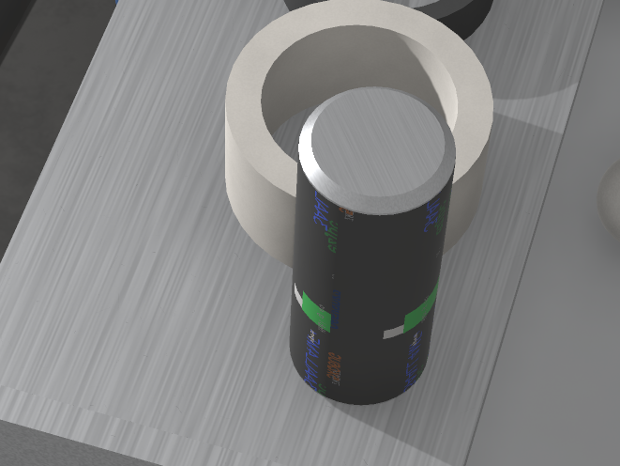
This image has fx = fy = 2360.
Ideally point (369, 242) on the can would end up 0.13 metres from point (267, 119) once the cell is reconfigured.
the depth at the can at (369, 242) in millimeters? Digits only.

794

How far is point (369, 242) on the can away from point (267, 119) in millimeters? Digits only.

161

